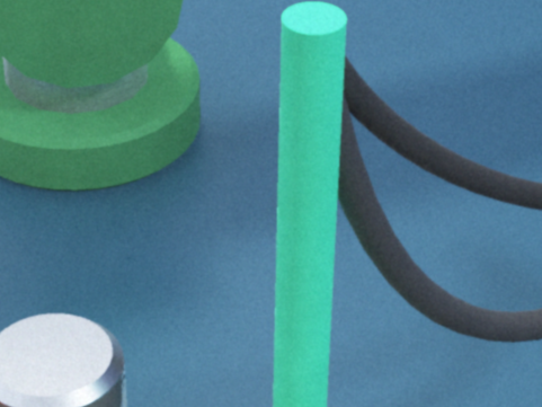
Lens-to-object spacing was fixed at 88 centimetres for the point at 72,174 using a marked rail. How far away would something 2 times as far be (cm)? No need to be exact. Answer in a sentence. That comes to 176 centimetres.
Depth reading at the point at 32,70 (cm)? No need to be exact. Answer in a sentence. The distance between the lens and the point at 32,70 is 85 centimetres.
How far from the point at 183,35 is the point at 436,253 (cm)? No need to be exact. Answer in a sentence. Measured point to point, the point at 436,253 and the point at 183,35 are 27 centimetres apart.
